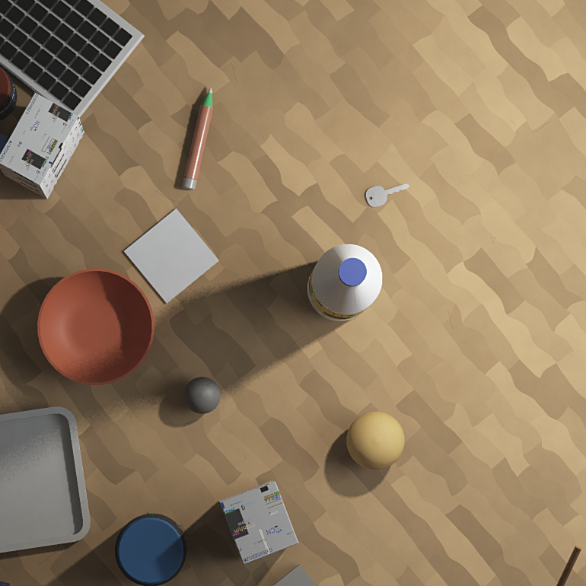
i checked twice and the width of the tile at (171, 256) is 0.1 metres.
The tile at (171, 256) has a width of 0.1 metres.
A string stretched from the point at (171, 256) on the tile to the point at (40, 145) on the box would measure 0.31 metres.
